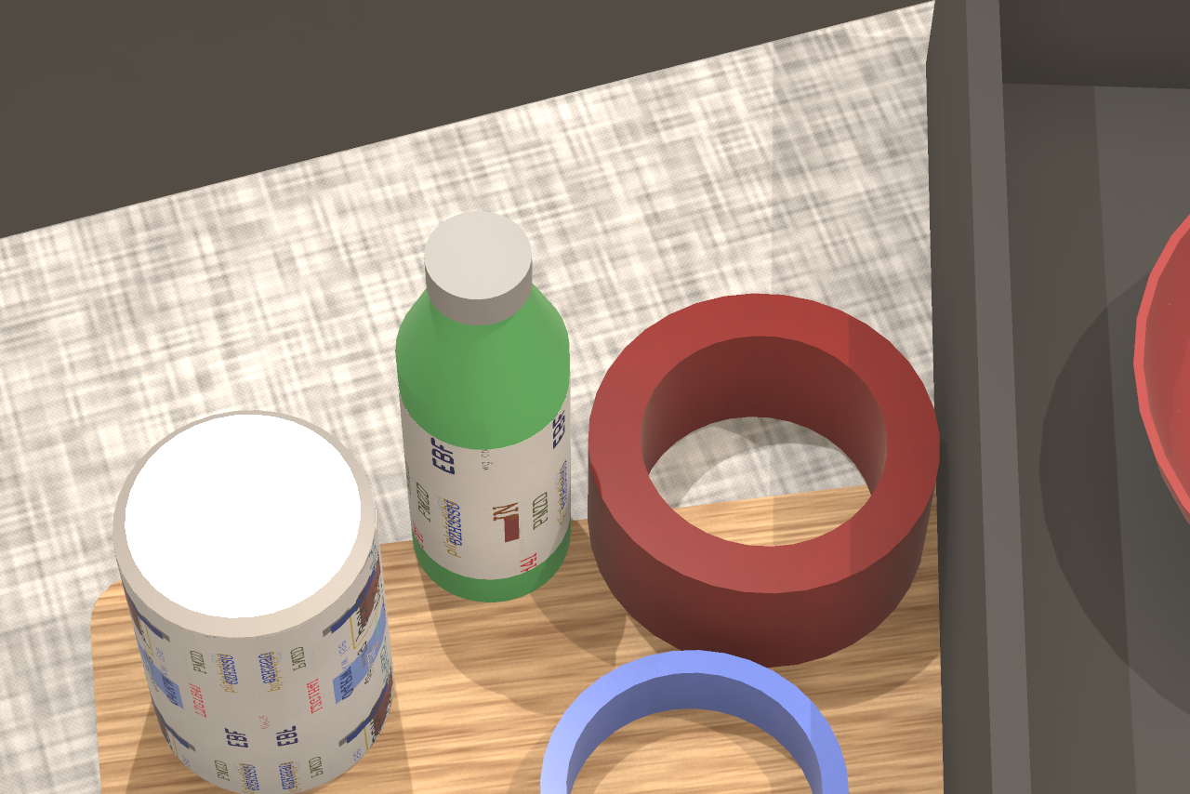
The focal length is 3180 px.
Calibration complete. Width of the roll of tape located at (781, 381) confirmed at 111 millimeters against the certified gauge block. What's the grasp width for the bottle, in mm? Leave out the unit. 52
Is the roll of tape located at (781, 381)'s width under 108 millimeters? no
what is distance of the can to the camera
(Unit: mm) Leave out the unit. 916
